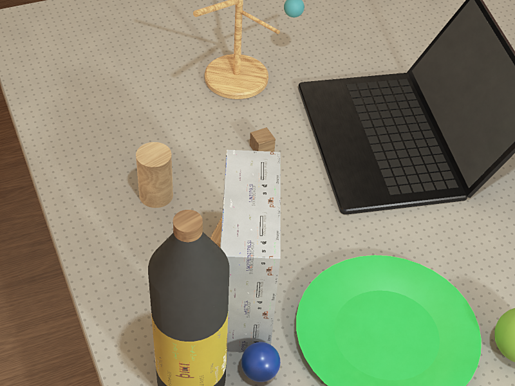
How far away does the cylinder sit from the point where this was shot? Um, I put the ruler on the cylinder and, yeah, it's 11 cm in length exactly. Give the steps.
True size: about 11.0 cm (from the question)
Endpoints: (153, 142), (155, 207)
Size in the image = sqrt((155 - 153)^2 + (207 - 142)^2) = 65 px
Focal length: about 840 px
Distance from the camera = focal length * true size / size in the image = 840 * 11.0 / 65 = 142.2 cm
